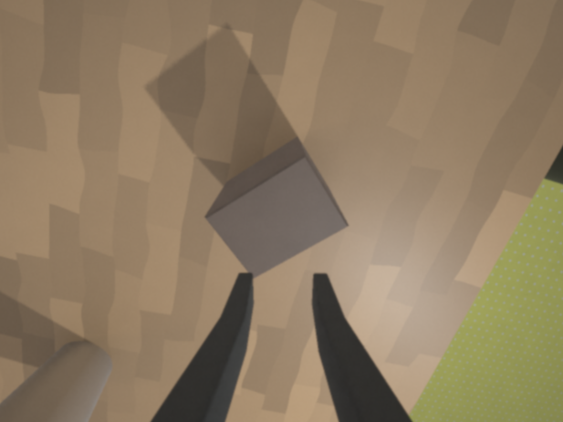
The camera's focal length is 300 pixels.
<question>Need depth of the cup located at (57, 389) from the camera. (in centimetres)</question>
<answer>Around 24 centimeters</answer>
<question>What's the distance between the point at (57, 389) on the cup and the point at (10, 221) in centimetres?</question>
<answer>Around 14.1 centimeters</answer>
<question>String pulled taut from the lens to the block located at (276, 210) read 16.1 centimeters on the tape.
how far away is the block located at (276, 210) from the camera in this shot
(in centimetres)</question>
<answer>16.1 centimeters</answer>
